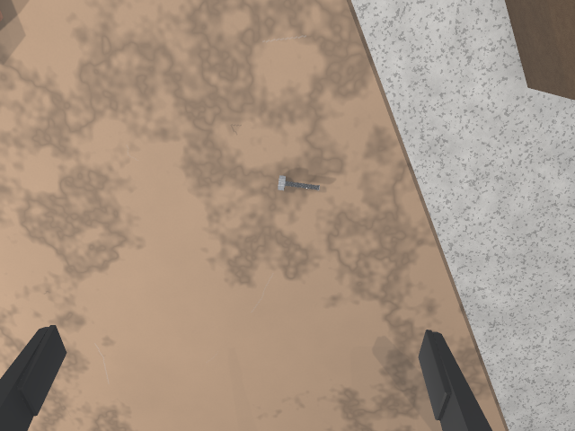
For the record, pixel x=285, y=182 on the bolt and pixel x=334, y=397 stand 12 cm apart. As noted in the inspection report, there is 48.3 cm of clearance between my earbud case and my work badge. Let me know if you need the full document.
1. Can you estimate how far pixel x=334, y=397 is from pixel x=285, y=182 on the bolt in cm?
12 cm
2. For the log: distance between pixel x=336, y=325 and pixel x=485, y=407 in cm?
~9 cm
